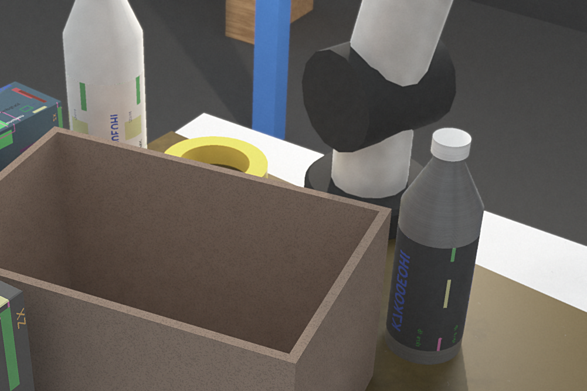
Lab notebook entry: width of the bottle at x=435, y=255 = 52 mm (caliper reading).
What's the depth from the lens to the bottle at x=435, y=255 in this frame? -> 723 mm.
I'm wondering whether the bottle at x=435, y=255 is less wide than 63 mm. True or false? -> True.
